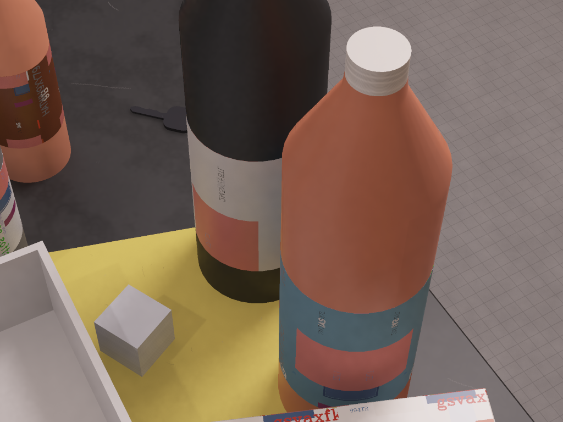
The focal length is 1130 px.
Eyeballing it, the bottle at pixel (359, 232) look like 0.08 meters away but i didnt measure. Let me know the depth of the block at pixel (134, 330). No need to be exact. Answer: The camera is 0.75 meters from the block at pixel (134, 330).
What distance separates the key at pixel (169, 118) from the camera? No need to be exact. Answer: Close to 0.91 meters.
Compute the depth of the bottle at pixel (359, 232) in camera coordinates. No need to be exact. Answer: 0.56 meters from the camera.
